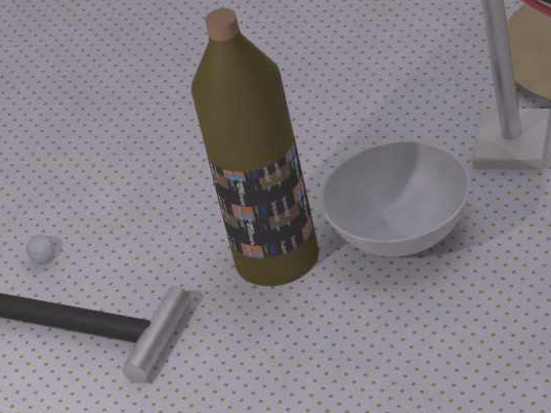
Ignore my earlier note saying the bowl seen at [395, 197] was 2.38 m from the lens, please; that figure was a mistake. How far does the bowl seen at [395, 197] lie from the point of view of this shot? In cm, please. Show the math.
Physical size ~ 14.8 cm
Edge pixels: (321, 198), (467, 198)
Apparent size = 467 - 321 = 146 px
Focal length ~ 2340 px
Depth = focal length * physical size / apparent size = 2340 * 14.8 / 146 = 237.2 cm
